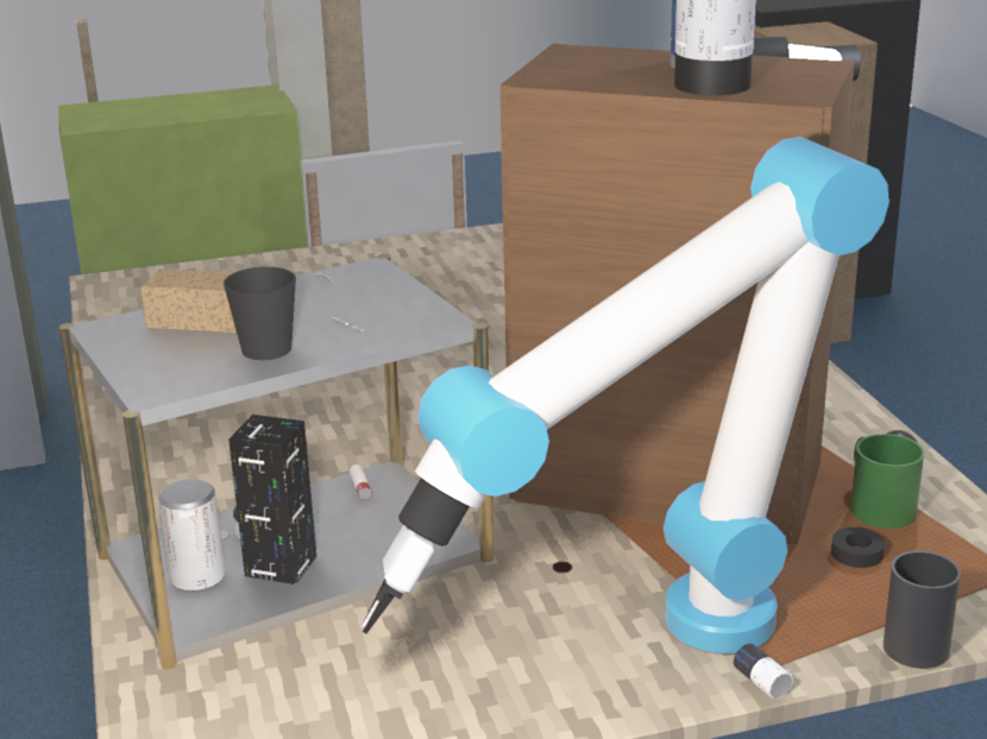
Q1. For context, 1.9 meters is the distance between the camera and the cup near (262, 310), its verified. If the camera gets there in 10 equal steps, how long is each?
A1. 0.19 meters

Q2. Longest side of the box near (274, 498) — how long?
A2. about 0.25 meters

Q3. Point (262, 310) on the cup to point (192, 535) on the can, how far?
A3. about 0.37 meters

